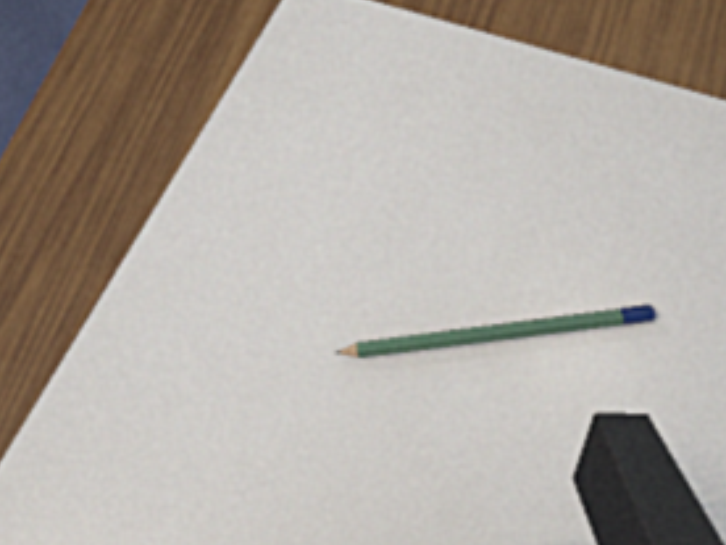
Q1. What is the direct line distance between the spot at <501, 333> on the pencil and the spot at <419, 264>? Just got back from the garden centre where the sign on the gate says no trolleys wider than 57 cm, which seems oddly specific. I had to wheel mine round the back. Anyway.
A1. Approximately 5.2 cm.

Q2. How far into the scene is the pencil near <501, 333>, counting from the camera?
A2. I'd estimate 39.3 cm.

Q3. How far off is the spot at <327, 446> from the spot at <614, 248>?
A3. My estimate is 16.3 cm.

